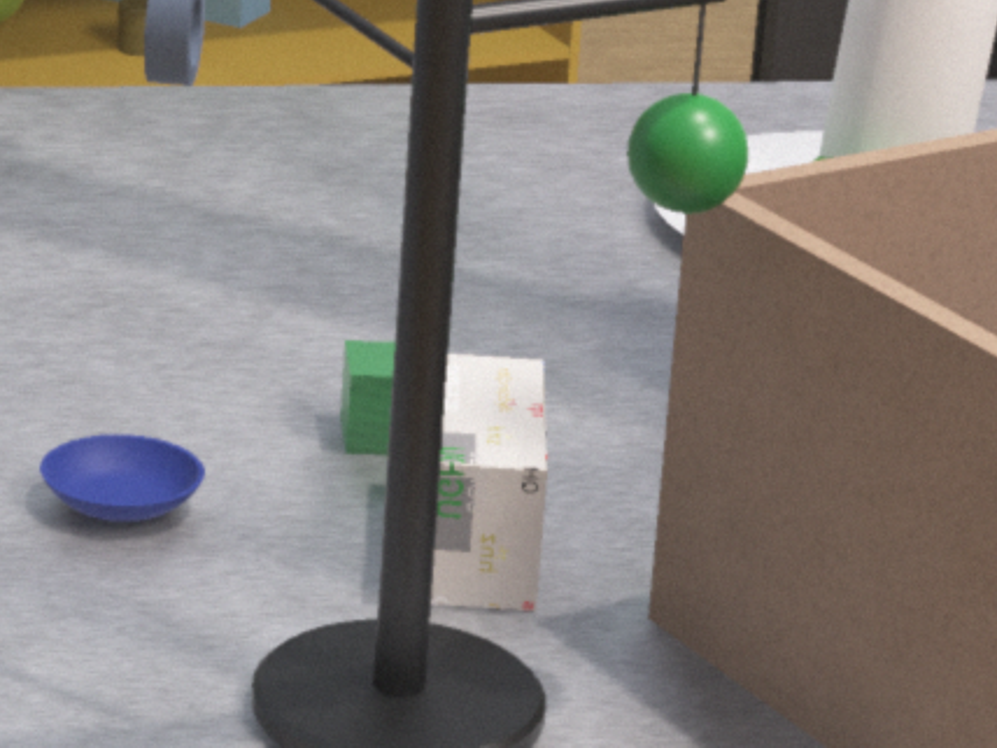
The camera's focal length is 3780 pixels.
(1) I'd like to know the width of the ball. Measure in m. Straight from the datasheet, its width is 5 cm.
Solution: 0.05 m
